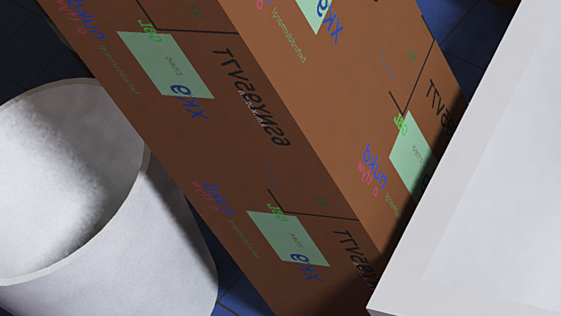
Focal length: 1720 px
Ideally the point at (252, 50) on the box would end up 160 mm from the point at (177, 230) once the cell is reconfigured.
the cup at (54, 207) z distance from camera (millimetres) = 671
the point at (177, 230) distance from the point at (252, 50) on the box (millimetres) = 152
